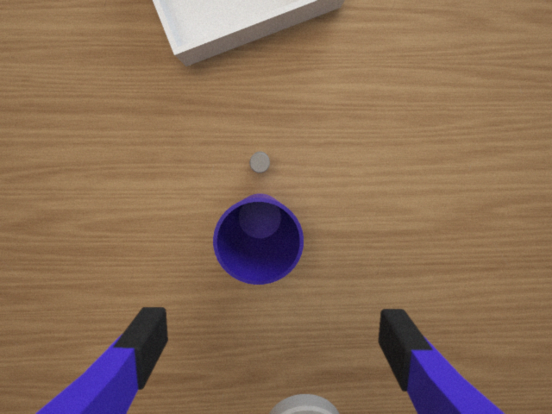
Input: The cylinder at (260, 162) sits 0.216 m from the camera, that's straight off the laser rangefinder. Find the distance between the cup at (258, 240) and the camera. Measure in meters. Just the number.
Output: 0.246
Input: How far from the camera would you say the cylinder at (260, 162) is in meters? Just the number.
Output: 0.216
